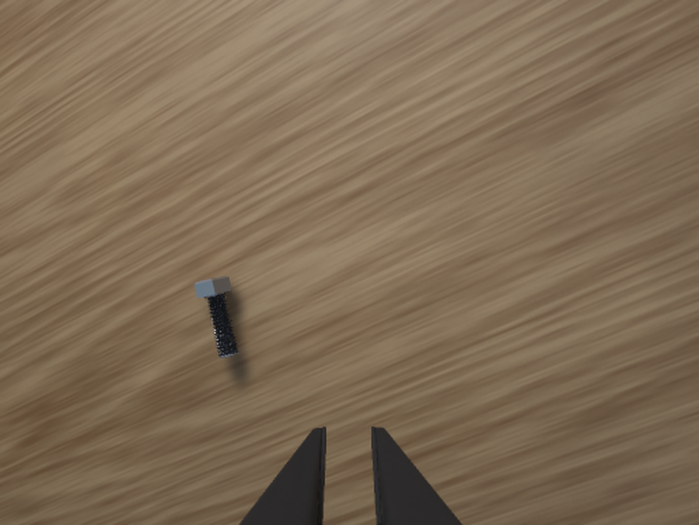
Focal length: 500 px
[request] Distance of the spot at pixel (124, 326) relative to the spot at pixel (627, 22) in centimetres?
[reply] 20.8 centimeters.
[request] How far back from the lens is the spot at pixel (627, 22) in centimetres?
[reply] 15.7 centimeters.
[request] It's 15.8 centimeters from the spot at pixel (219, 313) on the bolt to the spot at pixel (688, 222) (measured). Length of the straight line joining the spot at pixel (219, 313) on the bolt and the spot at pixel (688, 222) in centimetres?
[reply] 15.8 centimeters.
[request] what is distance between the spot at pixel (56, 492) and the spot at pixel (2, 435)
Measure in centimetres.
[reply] 3.5 centimeters.
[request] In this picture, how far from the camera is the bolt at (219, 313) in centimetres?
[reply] 18.4 centimeters.
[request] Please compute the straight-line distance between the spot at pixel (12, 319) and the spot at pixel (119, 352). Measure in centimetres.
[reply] 5.3 centimeters.
